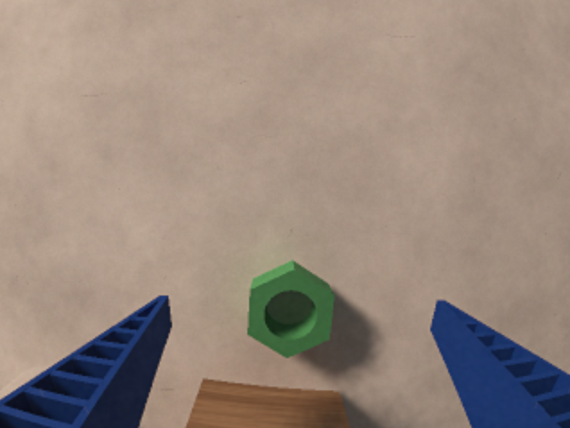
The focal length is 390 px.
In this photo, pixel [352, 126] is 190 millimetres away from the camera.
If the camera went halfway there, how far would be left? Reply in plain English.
That would be 95 millimetres.
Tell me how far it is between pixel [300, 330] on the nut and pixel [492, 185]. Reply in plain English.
131 millimetres
